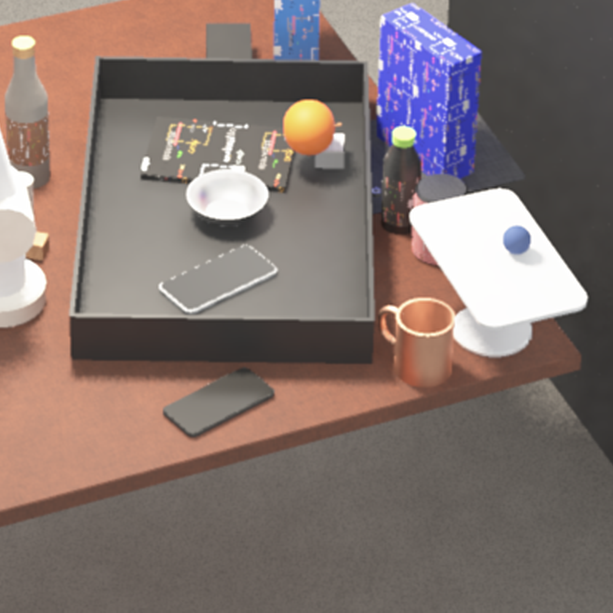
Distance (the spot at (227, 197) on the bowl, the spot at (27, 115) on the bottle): 1 foot
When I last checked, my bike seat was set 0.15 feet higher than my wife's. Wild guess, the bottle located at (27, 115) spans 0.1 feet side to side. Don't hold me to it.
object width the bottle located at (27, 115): 0.2 feet
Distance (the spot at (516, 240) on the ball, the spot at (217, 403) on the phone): 1.5 feet
